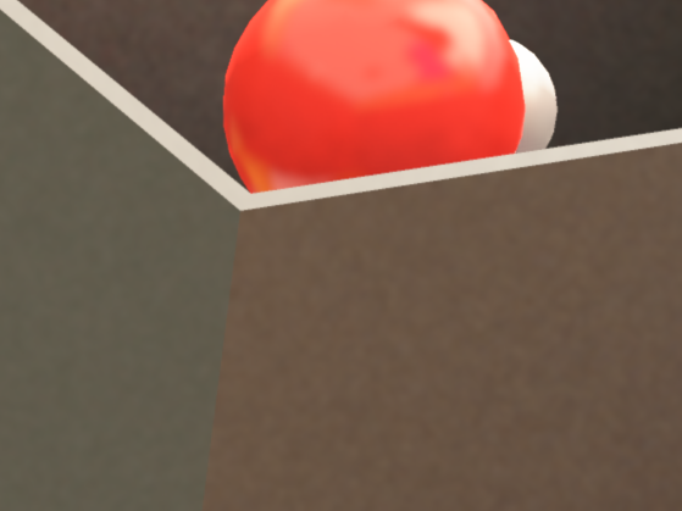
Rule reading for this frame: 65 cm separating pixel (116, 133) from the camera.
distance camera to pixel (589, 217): 66 cm
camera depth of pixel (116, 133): 65 cm
